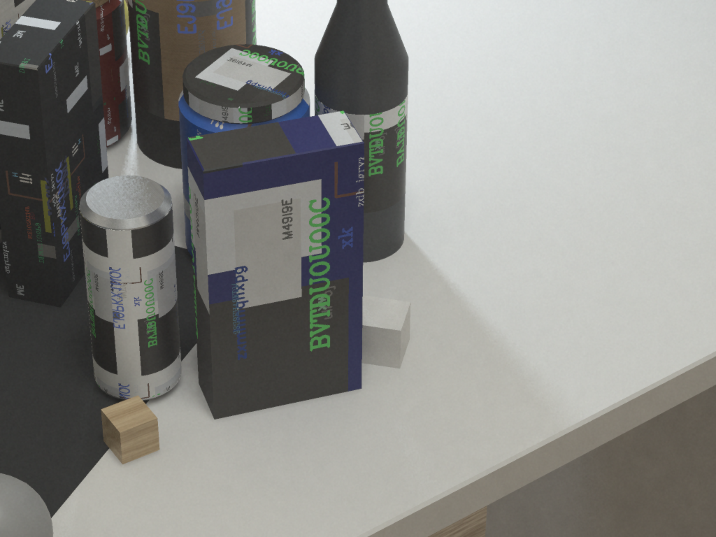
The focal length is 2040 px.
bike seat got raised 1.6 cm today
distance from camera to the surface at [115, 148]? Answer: 146 cm
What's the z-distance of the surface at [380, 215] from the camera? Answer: 133 cm
